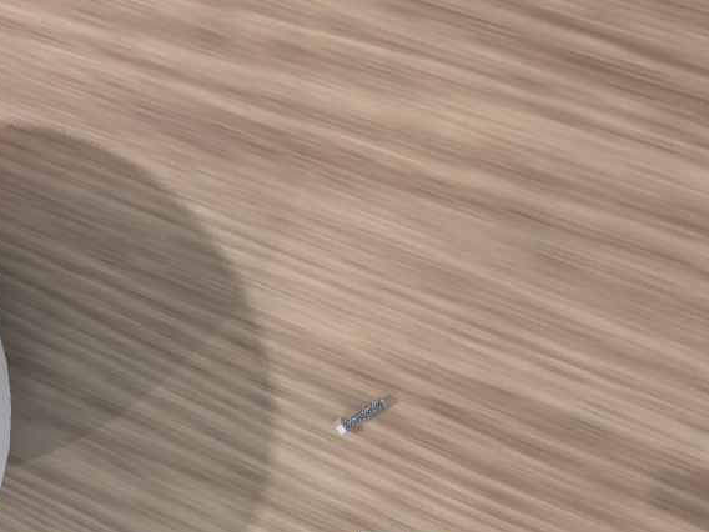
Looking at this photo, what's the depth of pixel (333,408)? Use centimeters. 18.4
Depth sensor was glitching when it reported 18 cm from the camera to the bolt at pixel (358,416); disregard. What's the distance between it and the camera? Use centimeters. 17.9
